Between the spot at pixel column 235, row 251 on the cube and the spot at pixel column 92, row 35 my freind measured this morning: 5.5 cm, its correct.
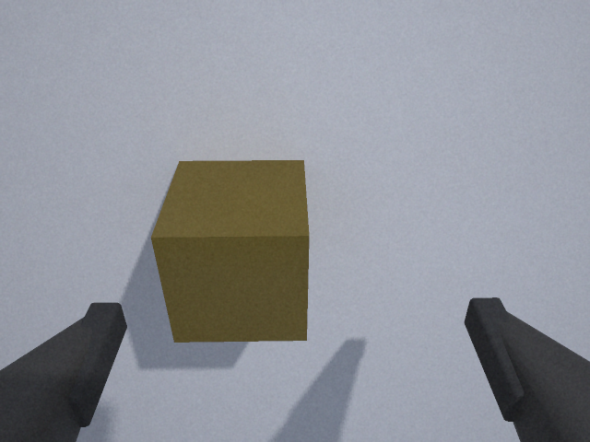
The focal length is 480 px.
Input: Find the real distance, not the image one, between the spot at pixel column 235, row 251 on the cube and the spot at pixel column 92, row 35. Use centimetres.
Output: 5.5 centimeters
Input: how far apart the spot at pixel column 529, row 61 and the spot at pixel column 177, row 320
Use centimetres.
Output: About 9.7 centimeters
